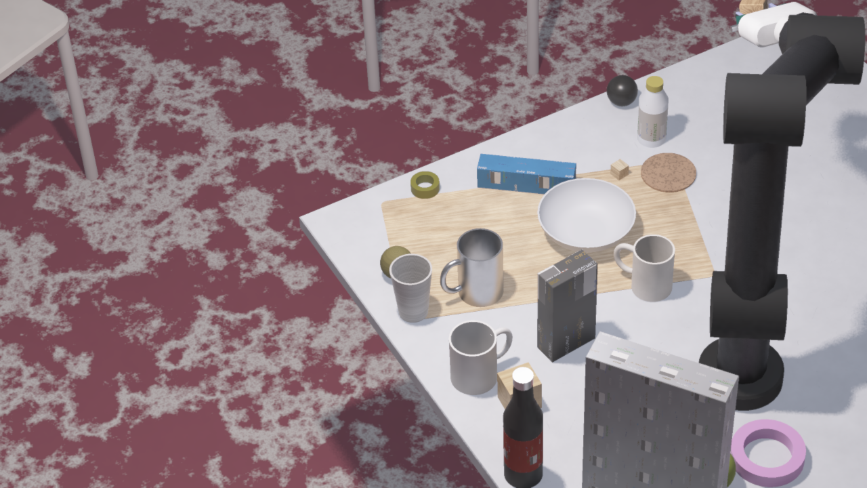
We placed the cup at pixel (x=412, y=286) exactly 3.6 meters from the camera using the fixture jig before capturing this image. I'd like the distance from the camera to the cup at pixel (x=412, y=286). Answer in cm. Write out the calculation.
Depth = 360.0 cm (from the question)
No estimate is needed, so the answer is 360.0 cm.
